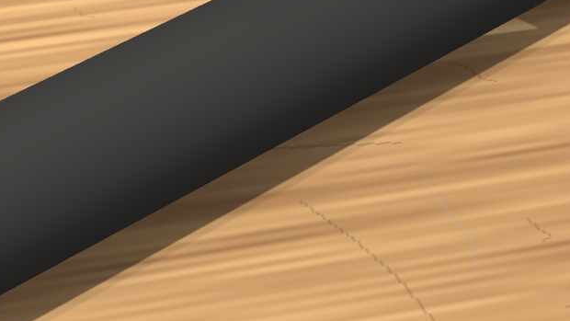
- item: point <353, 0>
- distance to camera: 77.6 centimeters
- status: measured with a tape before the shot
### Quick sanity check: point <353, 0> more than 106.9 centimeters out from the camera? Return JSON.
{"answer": false}

